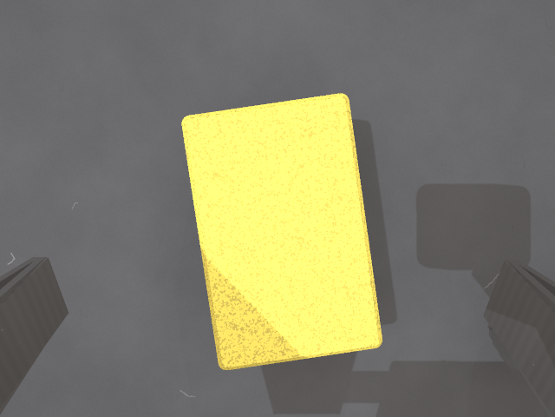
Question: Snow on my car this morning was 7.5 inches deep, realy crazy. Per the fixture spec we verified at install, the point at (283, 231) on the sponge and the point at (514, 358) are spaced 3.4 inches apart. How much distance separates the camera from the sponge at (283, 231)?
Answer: 5.7 inches

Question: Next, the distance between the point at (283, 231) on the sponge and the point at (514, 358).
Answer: 3.4 inches

